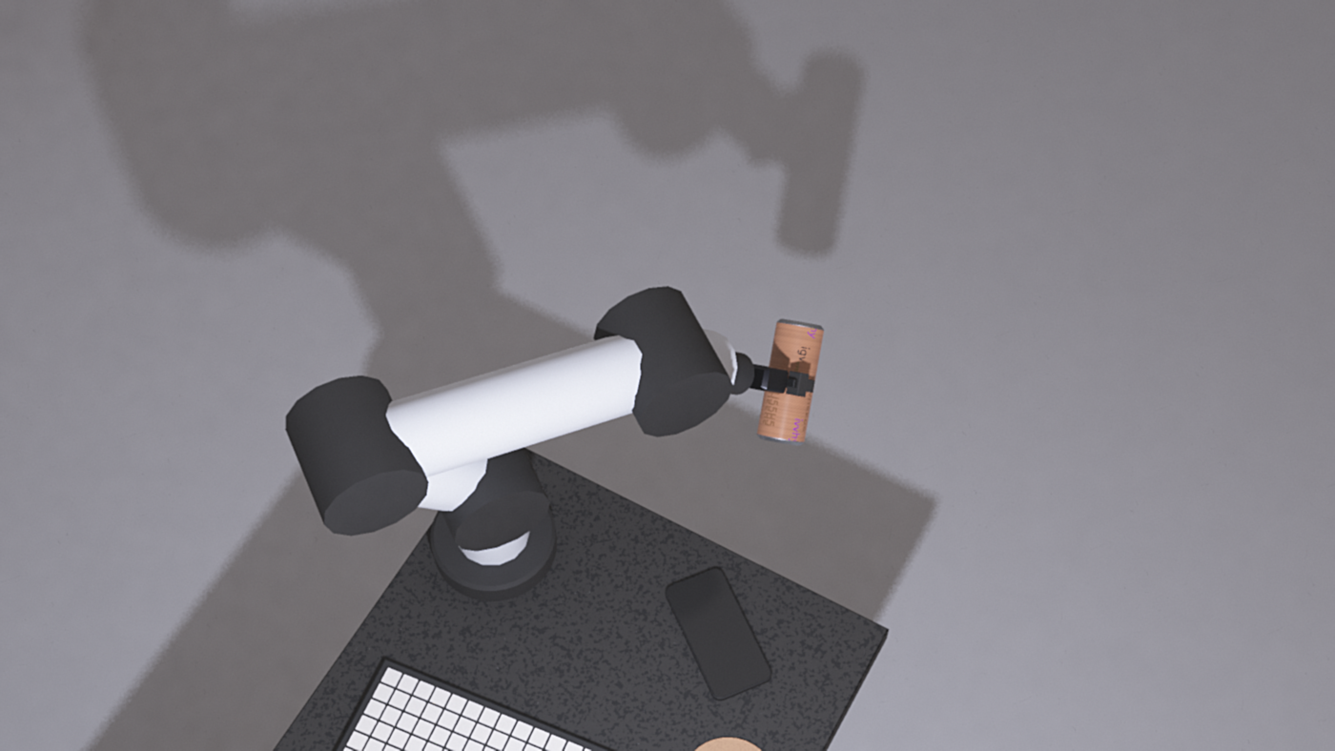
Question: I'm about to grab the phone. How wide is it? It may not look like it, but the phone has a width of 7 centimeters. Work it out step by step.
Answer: Real size ≈ 7.0 cm (given)
So the width is 7.0 cm.
